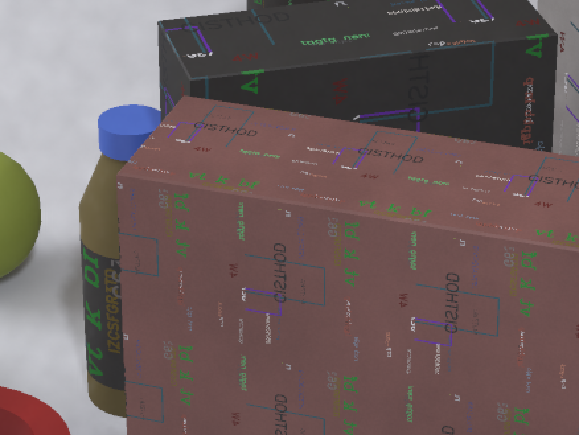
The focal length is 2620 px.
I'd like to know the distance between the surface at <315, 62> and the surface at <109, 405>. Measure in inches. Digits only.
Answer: 9.1
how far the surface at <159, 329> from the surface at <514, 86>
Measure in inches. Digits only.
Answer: 11.9
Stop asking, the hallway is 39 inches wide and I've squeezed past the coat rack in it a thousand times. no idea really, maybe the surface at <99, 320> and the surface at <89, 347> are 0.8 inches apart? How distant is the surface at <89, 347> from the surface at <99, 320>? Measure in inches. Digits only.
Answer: 0.9
